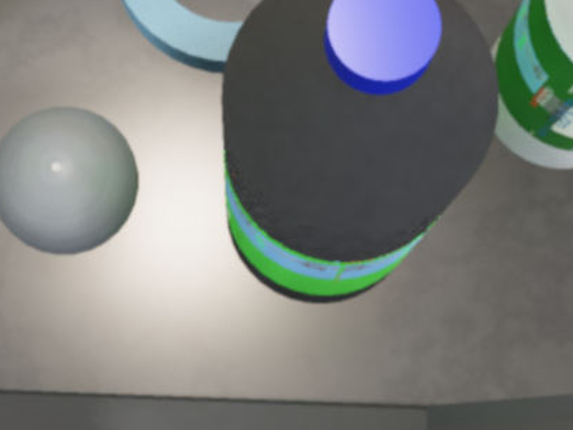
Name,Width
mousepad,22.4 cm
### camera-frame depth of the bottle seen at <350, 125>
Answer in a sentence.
The camera sees the bottle seen at <350, 125> at a depth of 43 cm.

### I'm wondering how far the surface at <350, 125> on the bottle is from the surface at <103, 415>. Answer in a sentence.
Taking depth into account, the surface at <350, 125> on the bottle and the surface at <103, 415> are 29 cm apart.

